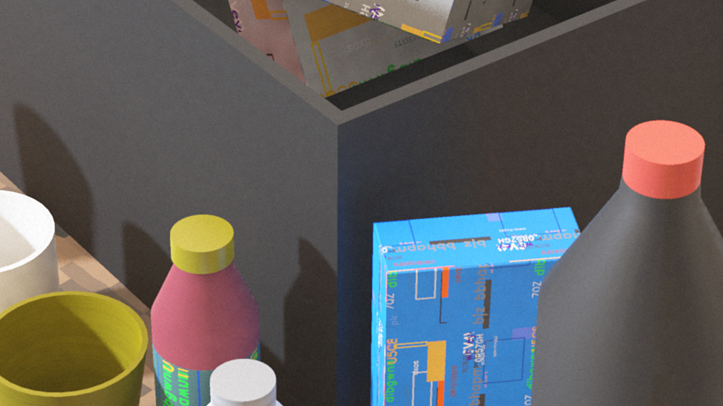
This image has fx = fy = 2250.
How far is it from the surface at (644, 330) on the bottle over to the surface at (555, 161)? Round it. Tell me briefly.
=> Straight line: 28 centimetres.
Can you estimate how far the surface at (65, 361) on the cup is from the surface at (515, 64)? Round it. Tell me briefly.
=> The distance is about 28 centimetres.
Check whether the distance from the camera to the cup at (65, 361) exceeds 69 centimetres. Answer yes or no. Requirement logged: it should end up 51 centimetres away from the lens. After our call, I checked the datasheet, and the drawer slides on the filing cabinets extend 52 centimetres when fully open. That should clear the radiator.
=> Yes
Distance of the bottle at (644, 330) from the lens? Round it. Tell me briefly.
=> 86 centimetres from the camera.
